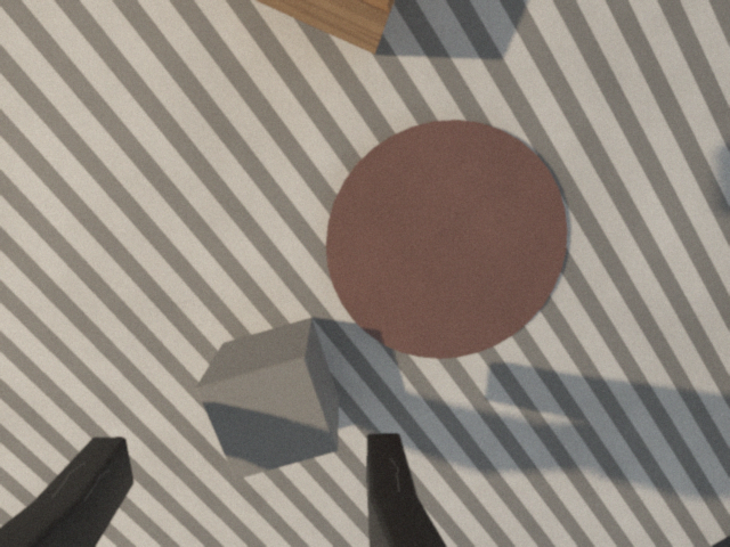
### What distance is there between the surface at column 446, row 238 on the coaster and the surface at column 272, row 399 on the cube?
89 mm

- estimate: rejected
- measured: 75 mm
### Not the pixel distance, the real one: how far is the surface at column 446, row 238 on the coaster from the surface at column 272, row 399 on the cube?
75 mm

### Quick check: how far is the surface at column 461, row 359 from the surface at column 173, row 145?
122 mm

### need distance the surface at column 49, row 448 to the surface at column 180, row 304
76 mm

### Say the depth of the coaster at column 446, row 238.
155 mm

